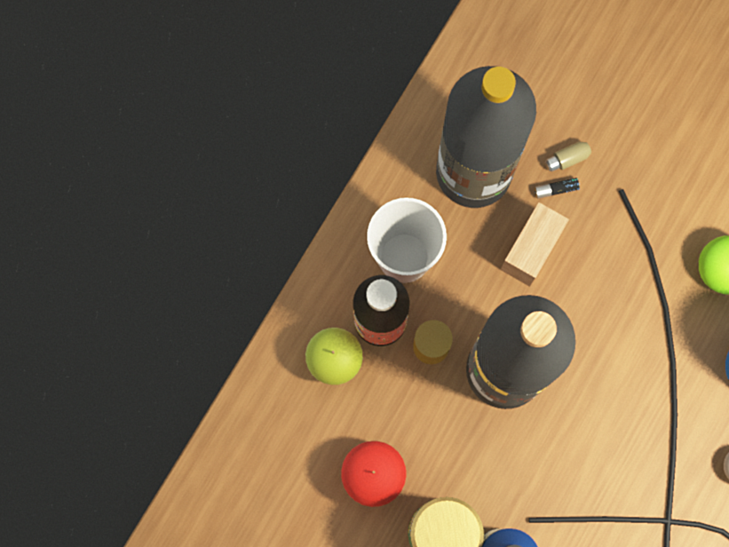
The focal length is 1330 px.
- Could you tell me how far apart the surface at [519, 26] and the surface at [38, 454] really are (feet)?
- around 3.7 feet
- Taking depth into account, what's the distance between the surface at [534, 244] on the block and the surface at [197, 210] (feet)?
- around 3.1 feet
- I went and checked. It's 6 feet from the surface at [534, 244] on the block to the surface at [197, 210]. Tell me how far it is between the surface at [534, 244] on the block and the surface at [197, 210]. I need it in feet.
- 6 feet
